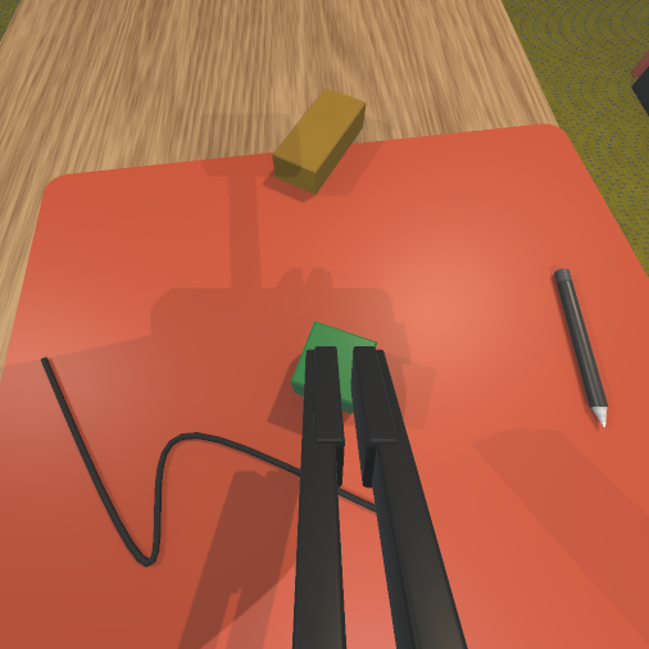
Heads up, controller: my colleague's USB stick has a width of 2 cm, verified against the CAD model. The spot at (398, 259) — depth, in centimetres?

Roughly 23 cm from the viewpoint.

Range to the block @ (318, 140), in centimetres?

The depth is 24 cm.

